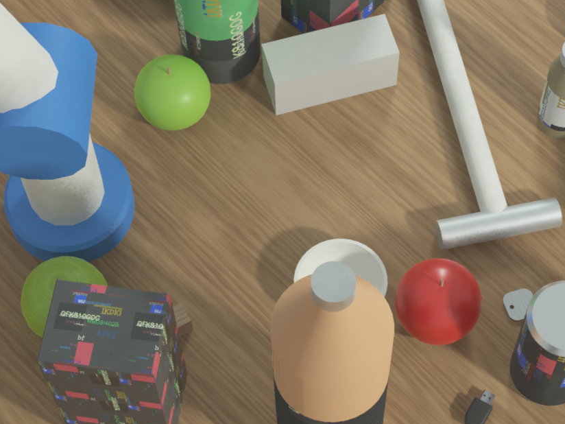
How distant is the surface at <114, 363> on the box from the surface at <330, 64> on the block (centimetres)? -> Roughly 39.3 centimeters.
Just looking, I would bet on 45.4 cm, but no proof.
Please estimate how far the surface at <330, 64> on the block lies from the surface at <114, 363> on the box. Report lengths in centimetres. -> Roughly 39.3 centimeters.
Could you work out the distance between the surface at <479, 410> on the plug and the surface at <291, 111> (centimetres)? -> Roughly 34.2 centimeters.
